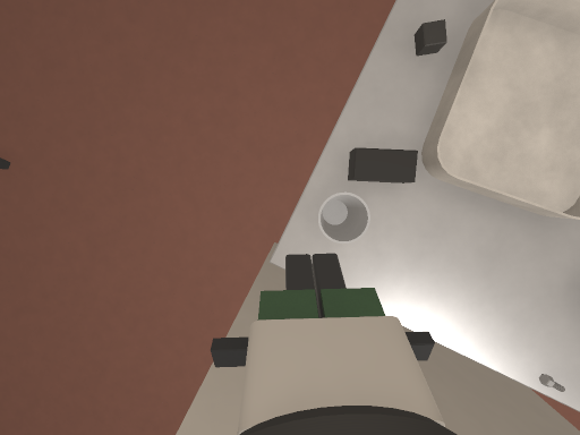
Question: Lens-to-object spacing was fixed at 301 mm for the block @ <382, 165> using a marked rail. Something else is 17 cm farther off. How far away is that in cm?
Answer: 47.1 cm

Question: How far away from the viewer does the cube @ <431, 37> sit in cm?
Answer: 29.7 cm

